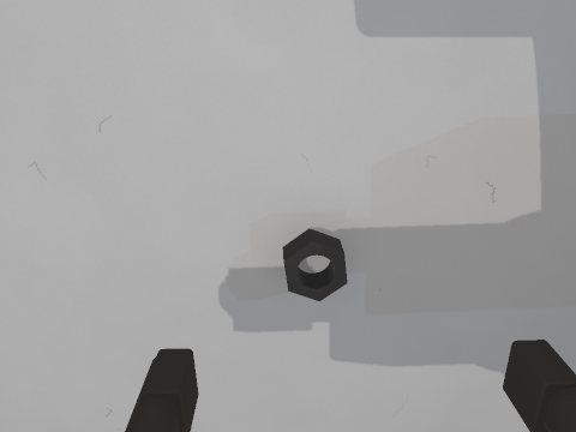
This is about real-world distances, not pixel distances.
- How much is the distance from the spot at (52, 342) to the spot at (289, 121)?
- ~4.6 inches
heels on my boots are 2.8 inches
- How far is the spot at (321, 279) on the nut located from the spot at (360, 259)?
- ~0.6 inches
